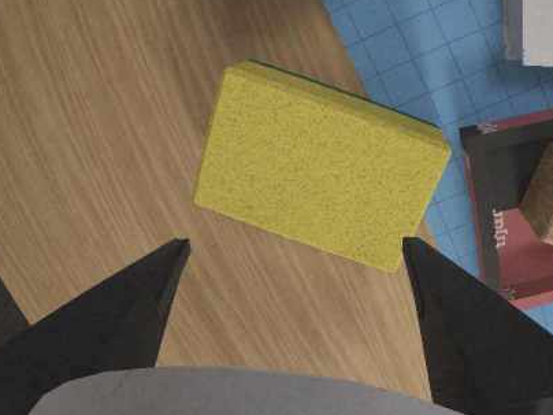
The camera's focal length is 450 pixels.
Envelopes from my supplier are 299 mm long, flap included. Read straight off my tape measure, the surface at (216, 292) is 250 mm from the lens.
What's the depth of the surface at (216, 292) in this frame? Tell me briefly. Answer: Depth: 250 mm.
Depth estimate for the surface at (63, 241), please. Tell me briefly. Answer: It's 261 mm away.
